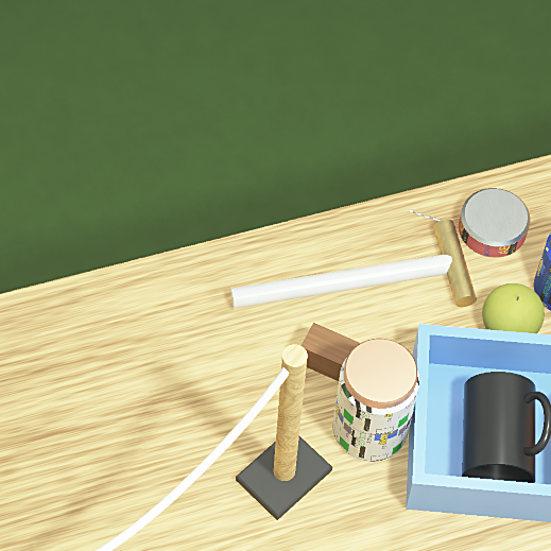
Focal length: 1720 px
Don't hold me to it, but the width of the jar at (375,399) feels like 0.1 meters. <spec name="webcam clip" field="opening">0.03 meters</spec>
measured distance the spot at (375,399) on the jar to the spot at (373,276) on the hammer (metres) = 0.26
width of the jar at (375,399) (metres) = 0.08
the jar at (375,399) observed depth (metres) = 1.85
